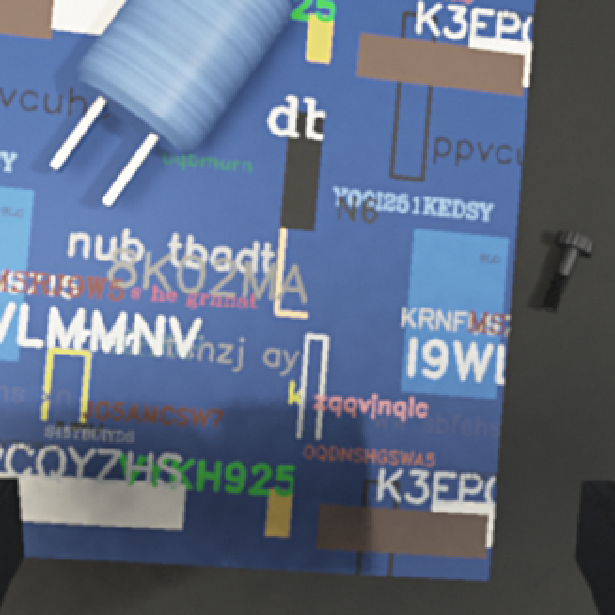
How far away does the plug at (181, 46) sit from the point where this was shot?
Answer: 19 cm, roughly.
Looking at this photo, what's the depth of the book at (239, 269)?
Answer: That's 21.5 cm.
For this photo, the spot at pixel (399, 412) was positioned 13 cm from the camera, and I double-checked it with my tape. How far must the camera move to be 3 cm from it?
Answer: That would be 10 cm.
